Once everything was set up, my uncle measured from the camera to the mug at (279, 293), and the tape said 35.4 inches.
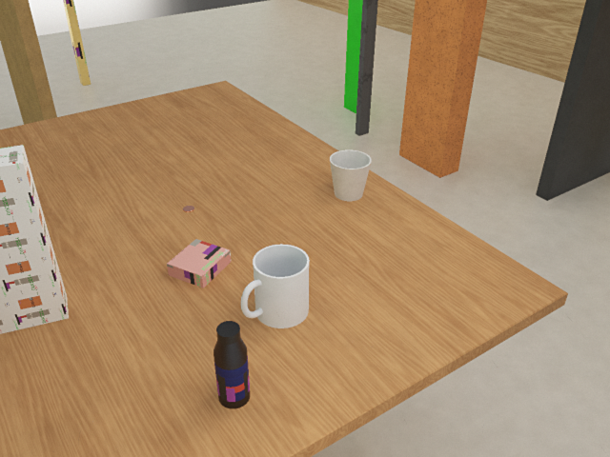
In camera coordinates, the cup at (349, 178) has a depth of 48 inches.
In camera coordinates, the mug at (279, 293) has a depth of 35.4 inches.
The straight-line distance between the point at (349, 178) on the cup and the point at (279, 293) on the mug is 15.8 inches.
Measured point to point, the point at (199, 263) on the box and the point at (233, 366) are 12.2 inches apart.
